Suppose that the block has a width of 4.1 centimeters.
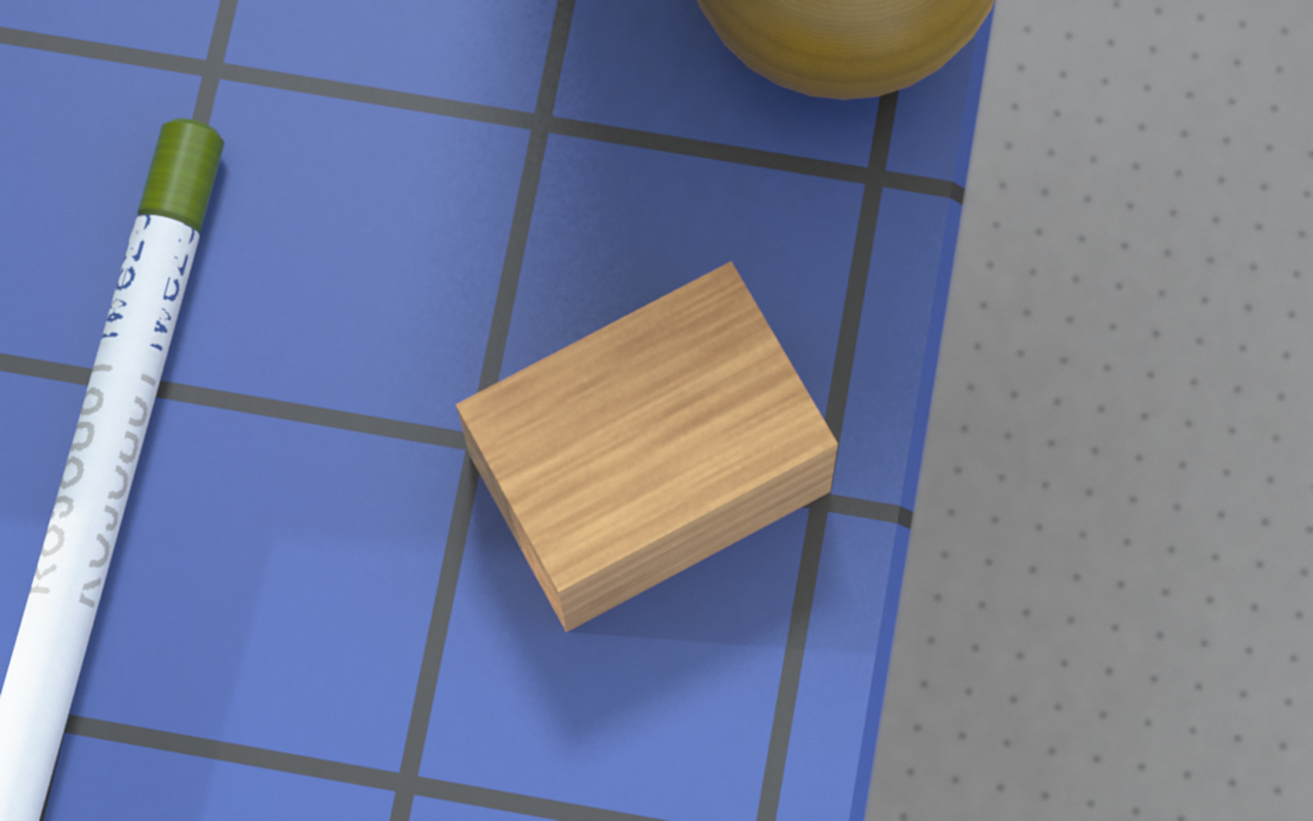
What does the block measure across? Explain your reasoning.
Physical span: about 4.1 cm (given)
No estimate is needed, so the answer is 4.1 cm.
